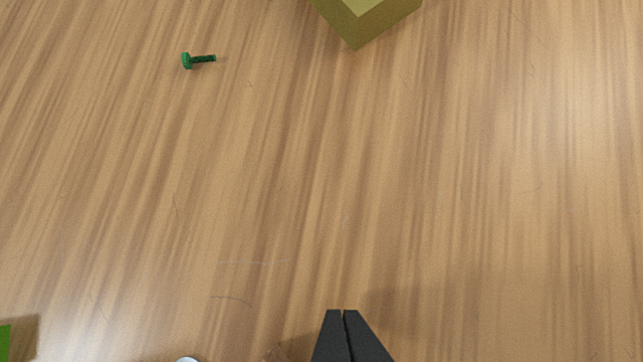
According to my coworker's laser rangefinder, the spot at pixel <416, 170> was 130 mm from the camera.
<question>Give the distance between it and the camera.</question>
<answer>130 mm.</answer>
